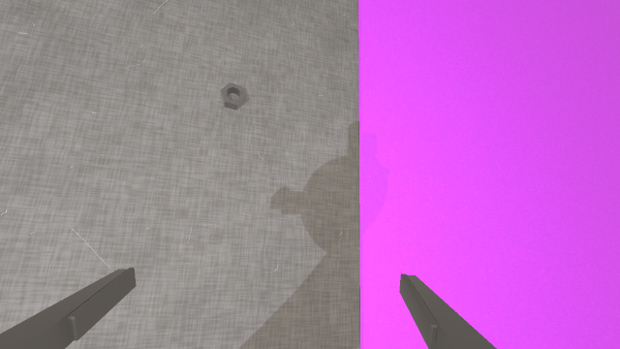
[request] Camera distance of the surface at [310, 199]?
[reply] ~0.341 meters.
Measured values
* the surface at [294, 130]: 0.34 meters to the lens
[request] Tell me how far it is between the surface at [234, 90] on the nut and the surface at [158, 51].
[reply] ~0.092 meters.
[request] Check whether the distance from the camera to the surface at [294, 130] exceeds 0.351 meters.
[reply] No.
